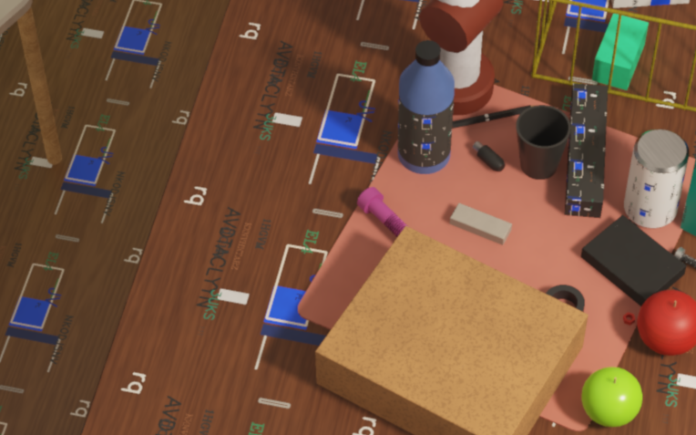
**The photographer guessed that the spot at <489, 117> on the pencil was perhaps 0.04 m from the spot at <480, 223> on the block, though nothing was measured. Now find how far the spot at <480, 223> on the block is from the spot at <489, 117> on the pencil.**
Roughly 0.17 m

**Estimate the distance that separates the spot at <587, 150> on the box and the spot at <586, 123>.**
Roughly 0.04 m

